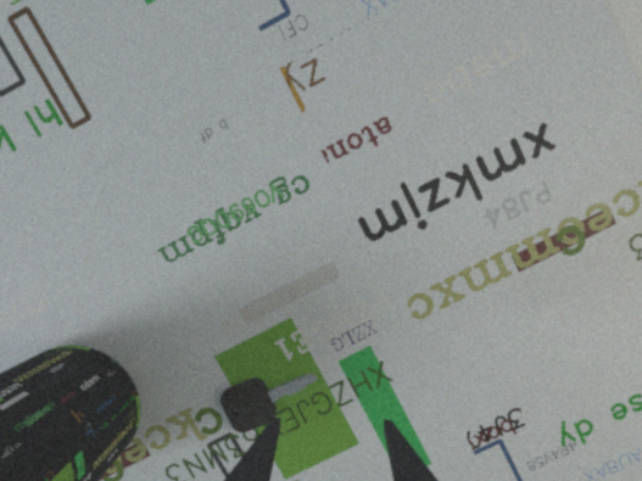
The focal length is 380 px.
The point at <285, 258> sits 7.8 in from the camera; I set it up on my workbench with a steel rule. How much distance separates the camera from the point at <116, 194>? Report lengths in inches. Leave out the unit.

7.7

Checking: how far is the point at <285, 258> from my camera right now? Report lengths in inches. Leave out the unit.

7.8

